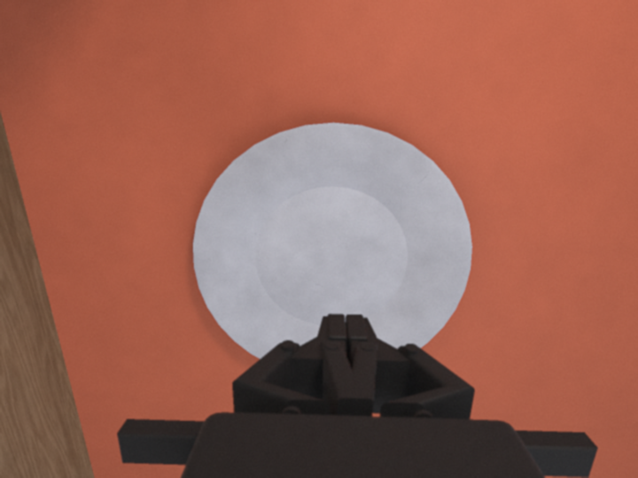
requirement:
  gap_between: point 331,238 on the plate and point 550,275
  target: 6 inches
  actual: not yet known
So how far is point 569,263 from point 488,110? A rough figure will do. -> 6 inches.
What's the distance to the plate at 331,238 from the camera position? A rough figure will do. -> 11 inches.
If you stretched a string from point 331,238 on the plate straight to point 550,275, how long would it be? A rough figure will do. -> 8 inches.
